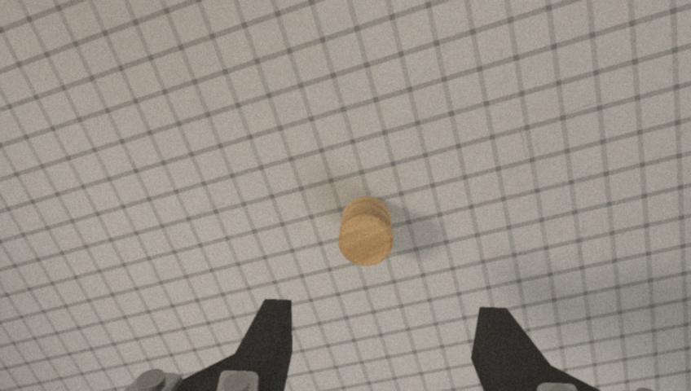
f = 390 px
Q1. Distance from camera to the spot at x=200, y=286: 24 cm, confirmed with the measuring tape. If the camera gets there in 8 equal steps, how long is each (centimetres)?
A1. 3

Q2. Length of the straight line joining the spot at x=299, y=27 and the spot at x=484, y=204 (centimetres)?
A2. 13.2

